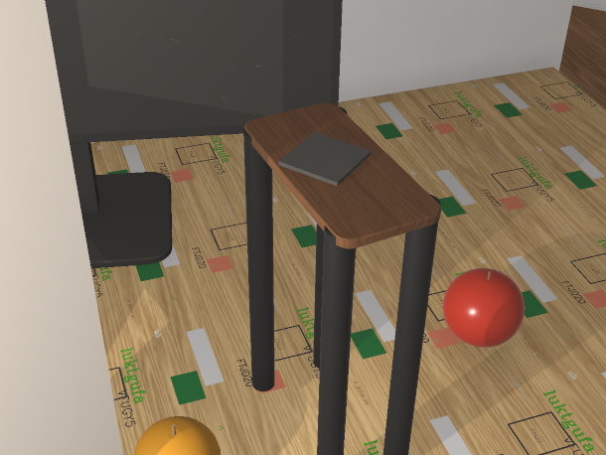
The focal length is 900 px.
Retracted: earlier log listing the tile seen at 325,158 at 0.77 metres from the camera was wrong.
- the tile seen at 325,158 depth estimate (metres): 0.64
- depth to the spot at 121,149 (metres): 1.16
